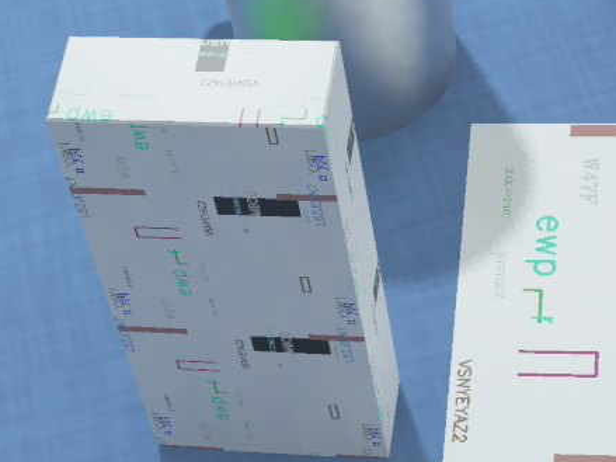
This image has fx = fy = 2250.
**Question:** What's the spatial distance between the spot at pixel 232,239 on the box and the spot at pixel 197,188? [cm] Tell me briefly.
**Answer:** Looks like 2.7 cm.

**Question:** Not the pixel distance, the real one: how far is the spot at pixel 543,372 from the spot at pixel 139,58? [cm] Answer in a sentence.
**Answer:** The distance is about 22 cm.

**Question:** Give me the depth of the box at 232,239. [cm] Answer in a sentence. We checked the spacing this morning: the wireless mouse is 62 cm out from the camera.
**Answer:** It's about 71.2 cm away.

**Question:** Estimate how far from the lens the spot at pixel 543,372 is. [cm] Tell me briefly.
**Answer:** 82.2 cm, roughly.

